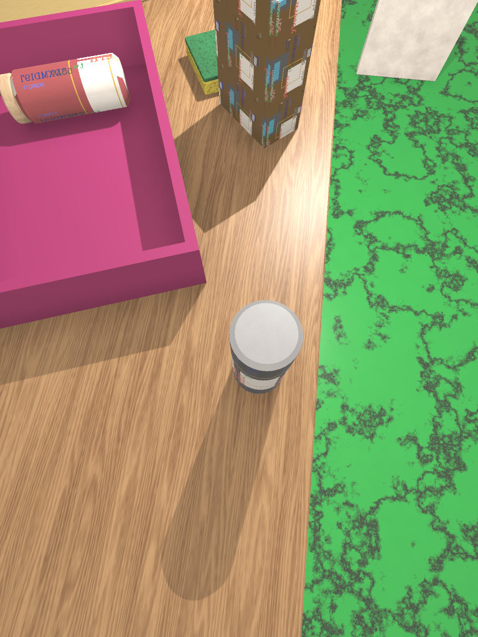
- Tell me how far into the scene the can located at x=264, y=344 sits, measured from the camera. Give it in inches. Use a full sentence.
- Measured from the camera, the can located at x=264, y=344 is 9.7 inches away.
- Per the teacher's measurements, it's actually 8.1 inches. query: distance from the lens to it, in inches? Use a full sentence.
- The scene depth at the can located at x=264, y=344 is 8.1 inches.
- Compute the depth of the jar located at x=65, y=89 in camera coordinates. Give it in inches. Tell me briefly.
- The jar located at x=65, y=89 sits 14.5 inches from the camera.
